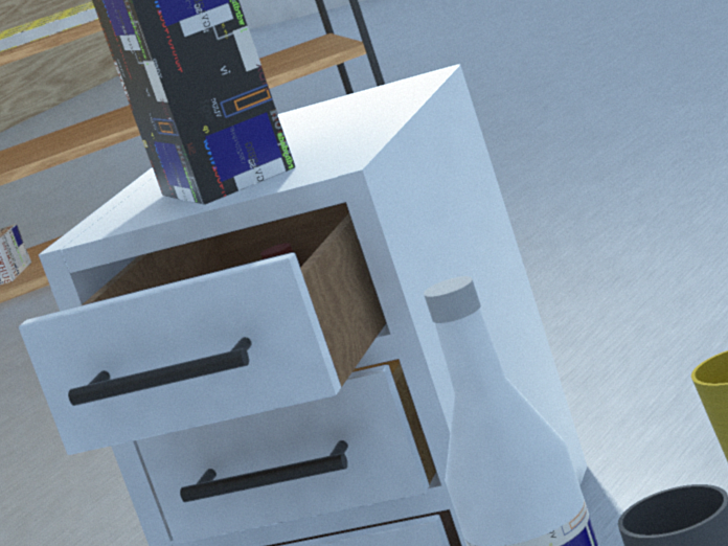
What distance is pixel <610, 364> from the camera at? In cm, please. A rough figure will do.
184 centimetres.

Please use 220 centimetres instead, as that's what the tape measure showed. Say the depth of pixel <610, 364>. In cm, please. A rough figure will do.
The depth is 220 centimetres.

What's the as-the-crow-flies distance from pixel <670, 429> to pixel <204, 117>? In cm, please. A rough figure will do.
It comes to 66 centimetres.

